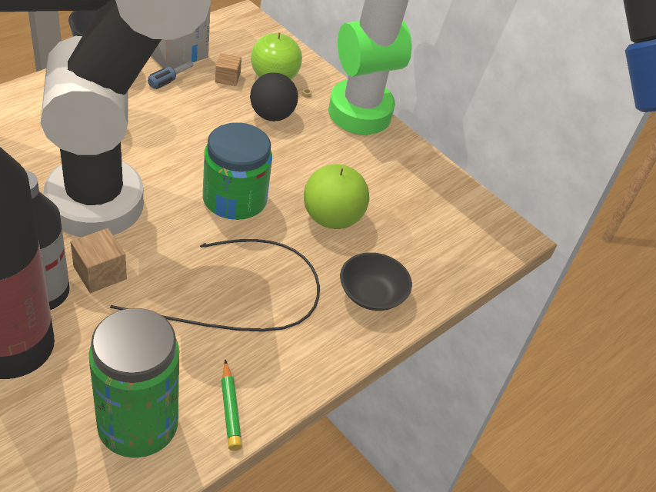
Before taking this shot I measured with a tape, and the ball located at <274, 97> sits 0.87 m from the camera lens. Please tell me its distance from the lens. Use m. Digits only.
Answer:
0.87
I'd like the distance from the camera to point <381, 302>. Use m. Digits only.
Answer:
0.757
